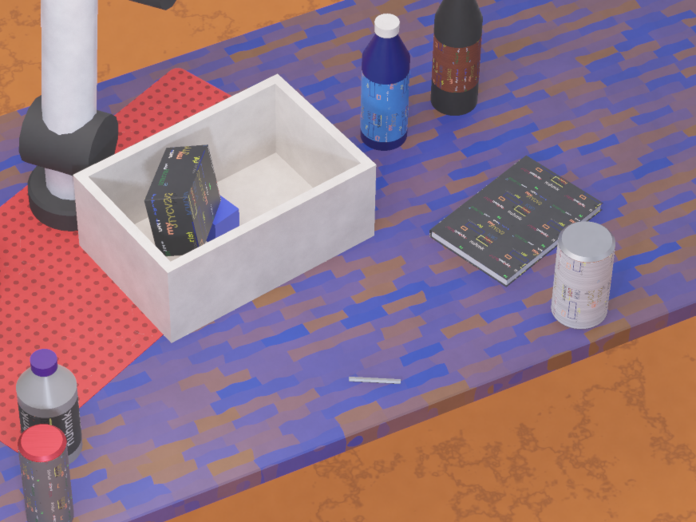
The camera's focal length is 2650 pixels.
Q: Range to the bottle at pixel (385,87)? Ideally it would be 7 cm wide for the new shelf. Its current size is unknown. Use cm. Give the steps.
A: True size ~ 5.8 cm
Edges: (362, 81), (409, 82)
Size in the image = sqrt((409 - 362)**2 + (82 - 81)**2) = 47 px
Distance = focal length * true size / size in the image = 2650 * 5.8 / 47 = 327.0 cm
